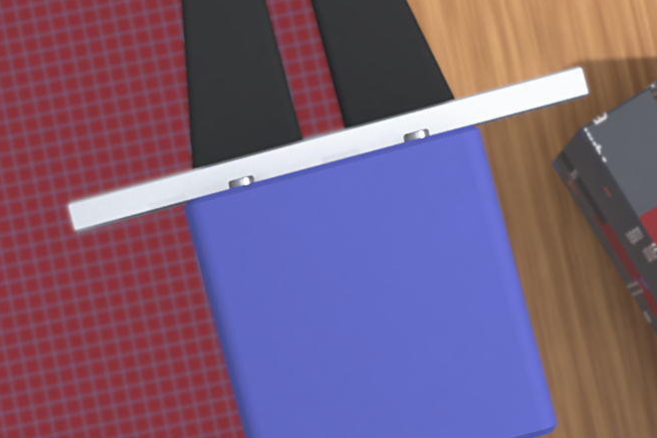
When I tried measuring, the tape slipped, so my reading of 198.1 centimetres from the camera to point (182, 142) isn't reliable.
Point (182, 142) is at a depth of 157.9 centimetres.
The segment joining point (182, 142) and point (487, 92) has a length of 116.6 centimetres.
